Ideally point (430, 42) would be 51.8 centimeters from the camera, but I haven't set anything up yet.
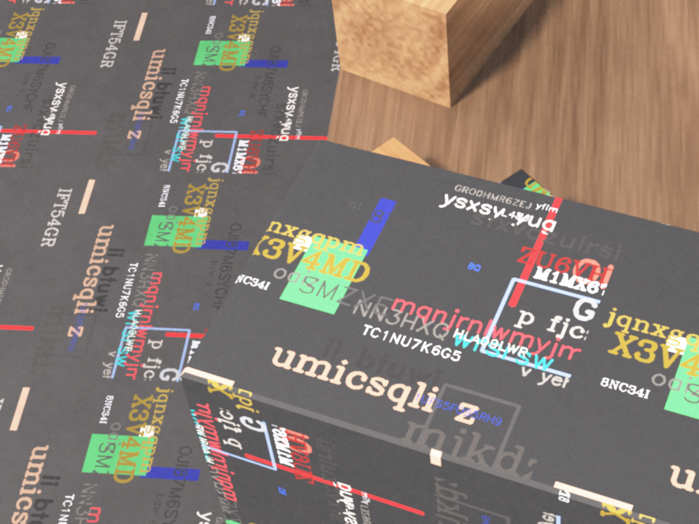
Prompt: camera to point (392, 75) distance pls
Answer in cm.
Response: 62 centimeters

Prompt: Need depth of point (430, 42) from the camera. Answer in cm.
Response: 59.2 centimeters

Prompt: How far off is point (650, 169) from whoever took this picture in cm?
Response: 58.3 centimeters

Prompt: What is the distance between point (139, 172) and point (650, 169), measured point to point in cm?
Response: 124.3 centimeters

